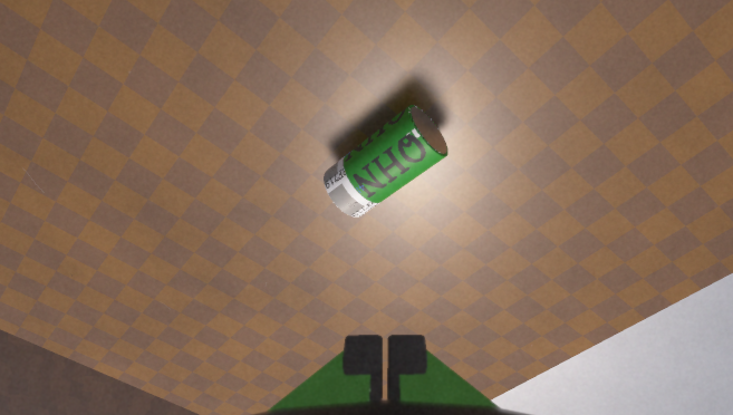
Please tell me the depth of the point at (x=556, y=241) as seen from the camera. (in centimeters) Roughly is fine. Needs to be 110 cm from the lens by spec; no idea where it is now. 23 cm.
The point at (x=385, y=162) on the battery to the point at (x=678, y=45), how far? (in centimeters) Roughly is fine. 12 cm.
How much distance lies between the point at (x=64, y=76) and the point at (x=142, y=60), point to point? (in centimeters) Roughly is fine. 4 cm.
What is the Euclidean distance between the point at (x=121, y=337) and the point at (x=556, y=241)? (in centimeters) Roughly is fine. 28 cm.
